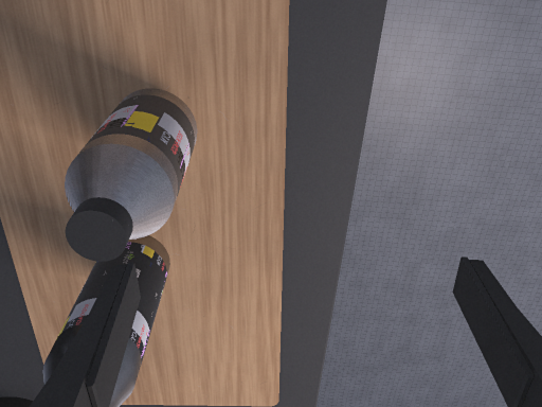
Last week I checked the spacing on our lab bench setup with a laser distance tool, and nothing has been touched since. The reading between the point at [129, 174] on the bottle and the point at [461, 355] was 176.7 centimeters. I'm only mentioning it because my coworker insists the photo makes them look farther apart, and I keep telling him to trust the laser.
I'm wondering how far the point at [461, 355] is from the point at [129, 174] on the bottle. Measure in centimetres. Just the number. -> 176.7
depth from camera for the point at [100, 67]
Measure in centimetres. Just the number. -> 39.5
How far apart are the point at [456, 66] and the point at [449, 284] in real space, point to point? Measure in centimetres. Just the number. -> 70.9
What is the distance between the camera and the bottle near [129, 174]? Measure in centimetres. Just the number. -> 29.9
